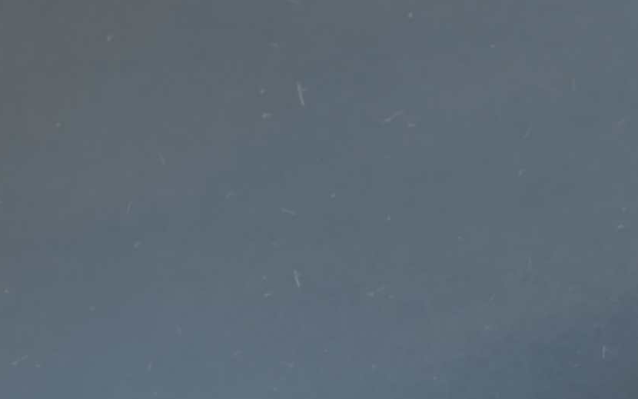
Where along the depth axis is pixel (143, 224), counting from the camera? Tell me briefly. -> Somewhere near 40.1 cm.
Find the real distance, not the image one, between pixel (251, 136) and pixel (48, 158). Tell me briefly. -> Roughly 3.6 cm in a straight line.
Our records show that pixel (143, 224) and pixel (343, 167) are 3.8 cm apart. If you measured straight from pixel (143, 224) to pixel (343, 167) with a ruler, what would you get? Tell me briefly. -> No need to estimate: it's 3.8 cm.
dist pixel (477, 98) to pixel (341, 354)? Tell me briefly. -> I get 10.7 cm.
